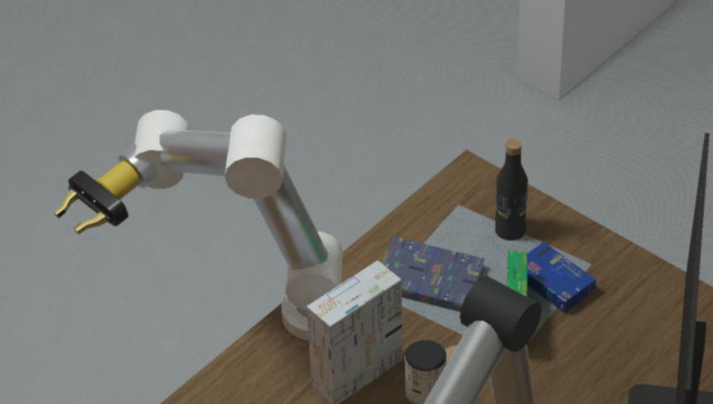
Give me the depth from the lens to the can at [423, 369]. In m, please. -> 3.46 m.
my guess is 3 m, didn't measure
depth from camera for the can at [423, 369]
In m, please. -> Somewhere near 3.46 m.
